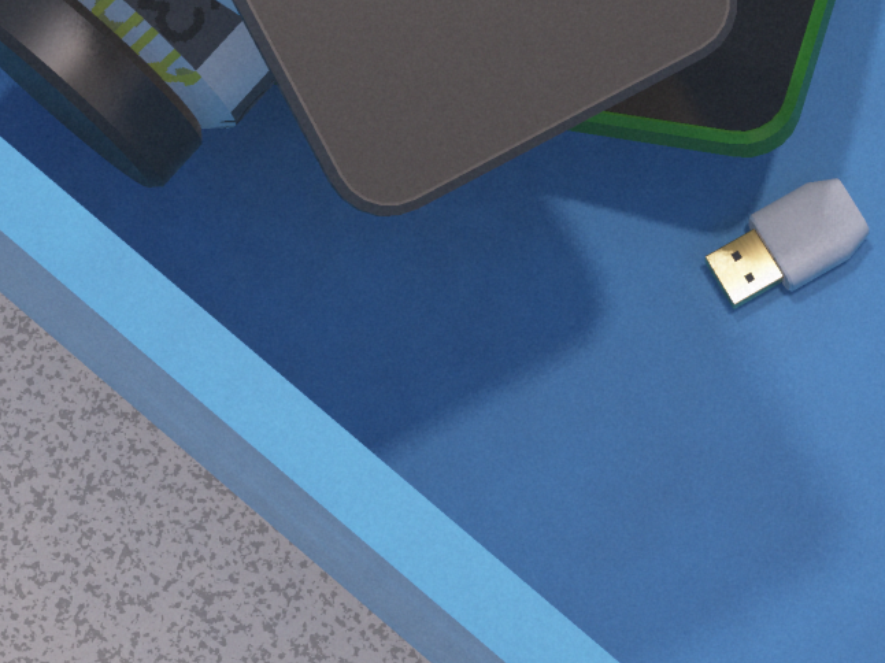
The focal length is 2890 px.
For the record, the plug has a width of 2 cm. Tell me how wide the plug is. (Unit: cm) 2 cm
